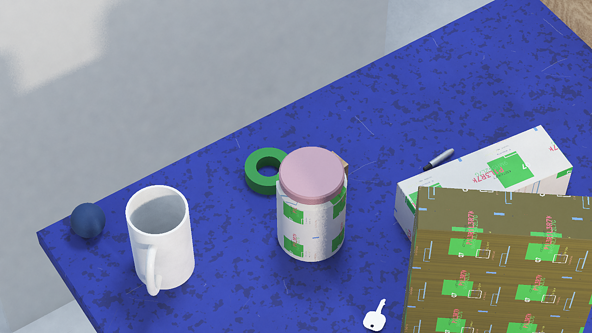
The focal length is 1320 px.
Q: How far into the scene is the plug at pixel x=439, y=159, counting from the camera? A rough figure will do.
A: ~1.7 m.
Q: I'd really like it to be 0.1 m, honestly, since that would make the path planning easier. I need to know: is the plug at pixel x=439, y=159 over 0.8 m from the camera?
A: Yes.
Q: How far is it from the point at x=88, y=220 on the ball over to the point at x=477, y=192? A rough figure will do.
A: ~0.5 m.
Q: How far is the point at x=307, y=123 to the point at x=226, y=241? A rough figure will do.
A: ~0.2 m.
